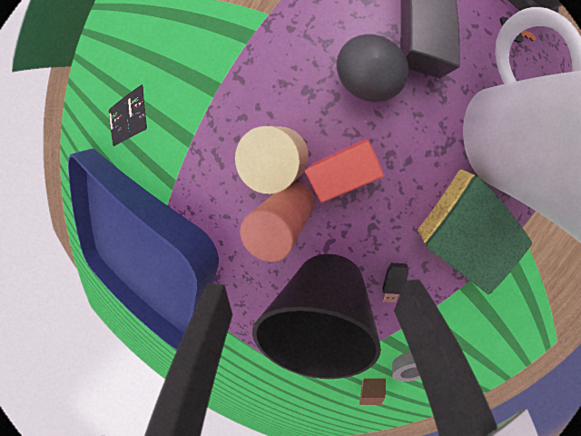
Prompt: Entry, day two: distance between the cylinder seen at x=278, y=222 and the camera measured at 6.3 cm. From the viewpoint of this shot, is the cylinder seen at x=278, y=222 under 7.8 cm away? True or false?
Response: true

